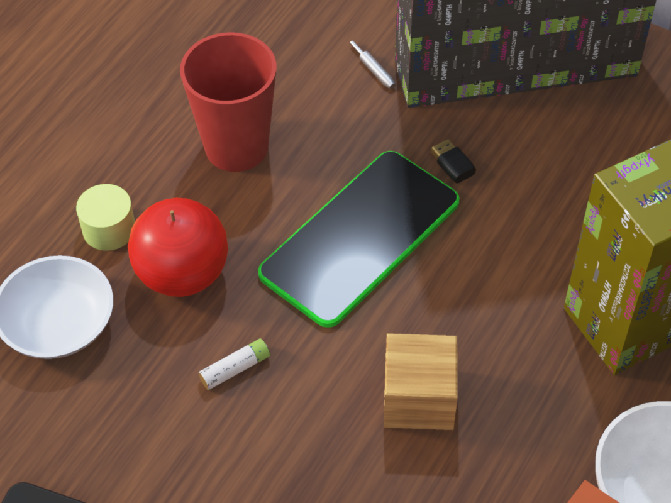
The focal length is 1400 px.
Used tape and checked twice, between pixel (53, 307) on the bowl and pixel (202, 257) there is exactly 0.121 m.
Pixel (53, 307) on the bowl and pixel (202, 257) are 0.121 m apart.
